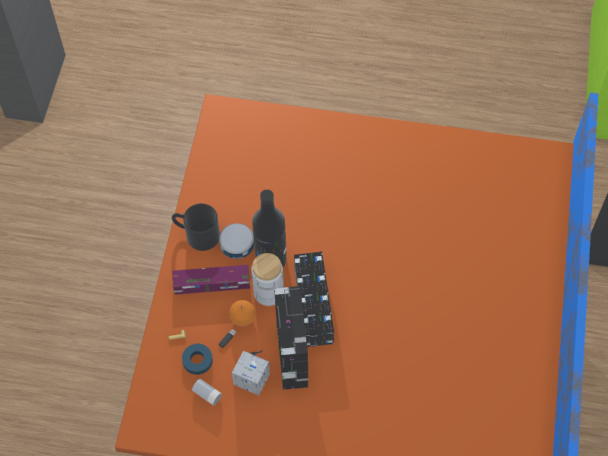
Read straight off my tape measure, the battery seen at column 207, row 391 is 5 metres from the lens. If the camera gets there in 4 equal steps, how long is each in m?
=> 1.25
